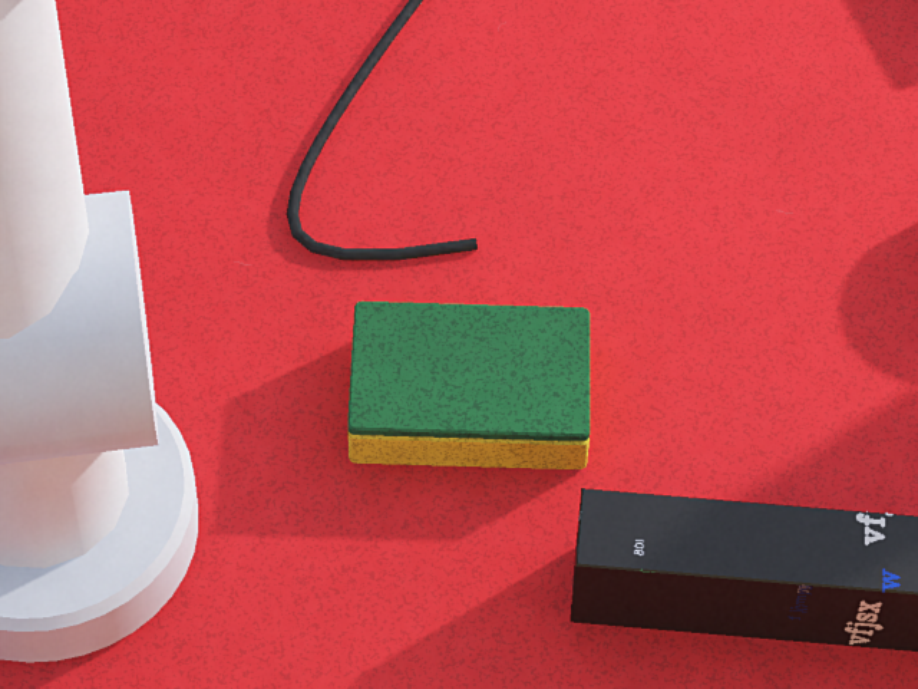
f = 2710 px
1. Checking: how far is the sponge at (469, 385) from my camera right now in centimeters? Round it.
119 centimeters
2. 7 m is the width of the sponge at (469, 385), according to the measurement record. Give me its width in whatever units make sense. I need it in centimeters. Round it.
Roughly 7 centimeters. The 7 m figure must have the wrong number or unit.
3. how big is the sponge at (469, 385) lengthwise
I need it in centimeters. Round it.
10 centimeters
